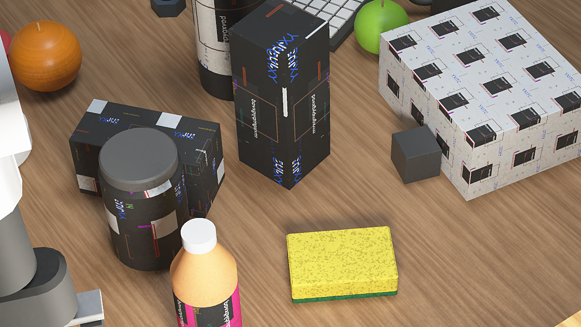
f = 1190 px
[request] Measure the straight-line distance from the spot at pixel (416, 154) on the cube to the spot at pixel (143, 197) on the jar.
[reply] approximately 11.9 inches
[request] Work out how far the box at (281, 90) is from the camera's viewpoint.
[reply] approximately 46.2 inches
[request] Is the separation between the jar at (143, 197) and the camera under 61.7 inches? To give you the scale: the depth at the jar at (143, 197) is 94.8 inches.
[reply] no
